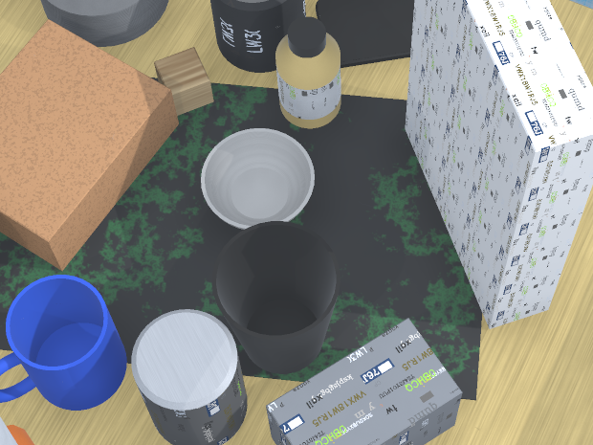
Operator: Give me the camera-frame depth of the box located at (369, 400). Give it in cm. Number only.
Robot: 95.6
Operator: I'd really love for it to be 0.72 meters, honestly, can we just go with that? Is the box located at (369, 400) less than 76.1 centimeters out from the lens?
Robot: No
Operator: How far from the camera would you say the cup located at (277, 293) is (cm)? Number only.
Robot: 106.4
